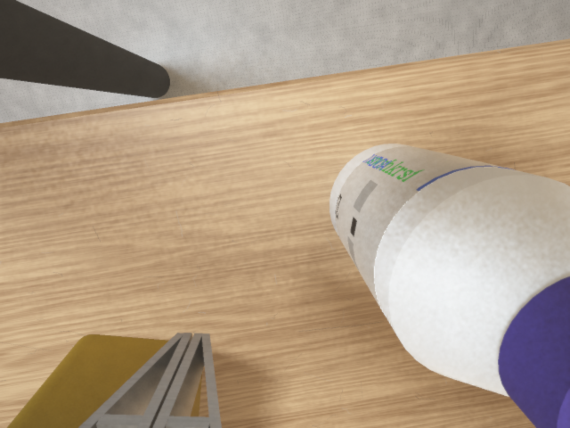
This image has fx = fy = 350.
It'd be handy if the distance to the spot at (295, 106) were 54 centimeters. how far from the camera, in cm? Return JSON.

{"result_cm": 14.7}

